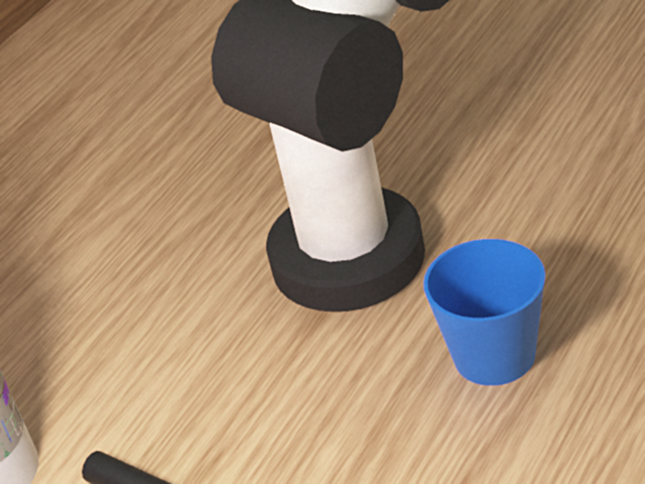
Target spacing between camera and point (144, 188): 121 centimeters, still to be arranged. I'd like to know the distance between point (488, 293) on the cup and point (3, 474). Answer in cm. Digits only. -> 39.2
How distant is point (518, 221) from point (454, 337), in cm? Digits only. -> 20.4
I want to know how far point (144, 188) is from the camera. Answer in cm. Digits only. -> 138.1
